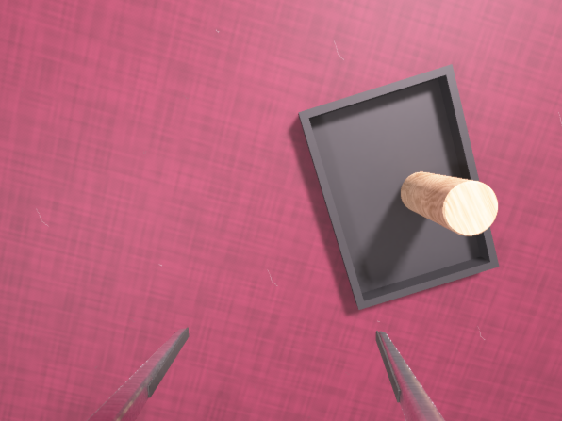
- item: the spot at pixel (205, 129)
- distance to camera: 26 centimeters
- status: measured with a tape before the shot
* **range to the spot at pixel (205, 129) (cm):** 26
